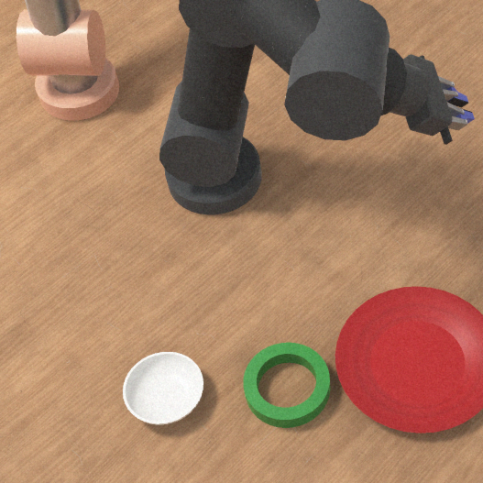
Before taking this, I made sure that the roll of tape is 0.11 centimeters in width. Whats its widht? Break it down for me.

0.11 centimeters can't be right, so I'll go by the picture.
Distance ≈ 115.8 cm
Edge pixels: (243, 385), (329, 385)
Size in pixels = 329 - 243 = 86 px
Focal length ≈ 920 px
Real size = distance * size in pixels / focal length = 115.8 * 86 / 920 = 10.8 cm
